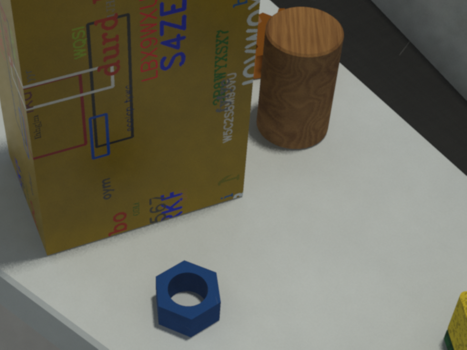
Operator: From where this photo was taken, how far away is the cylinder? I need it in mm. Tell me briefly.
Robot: It's roughly 434 mm from the lens.
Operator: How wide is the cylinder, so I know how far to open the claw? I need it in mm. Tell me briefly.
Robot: The cylinder: about 35 mm.
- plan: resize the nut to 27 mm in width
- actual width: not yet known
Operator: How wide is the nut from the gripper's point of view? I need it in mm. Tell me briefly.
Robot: 26 mm
